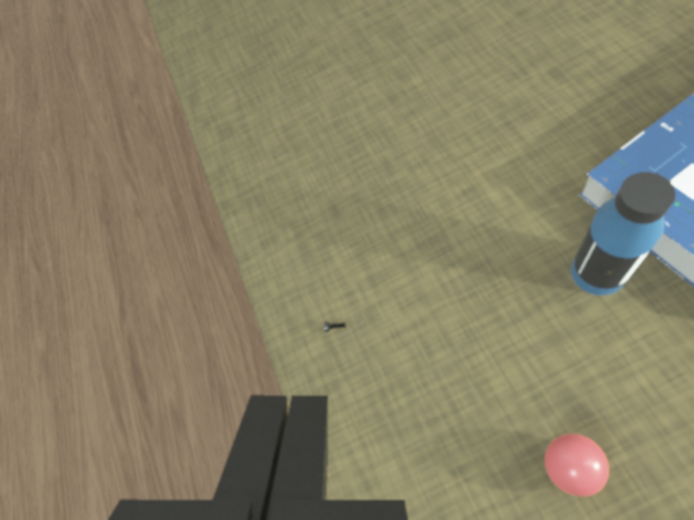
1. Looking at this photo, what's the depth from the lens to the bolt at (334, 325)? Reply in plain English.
The bolt at (334, 325) is at a depth of 42.5 cm.
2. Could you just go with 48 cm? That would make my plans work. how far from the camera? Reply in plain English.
Along the camera's viewing axis, the bolt at (334, 325) is 42.5 cm out.
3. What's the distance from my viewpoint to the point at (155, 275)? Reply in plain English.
The camera sees the point at (155, 275) at a depth of 137.4 cm.
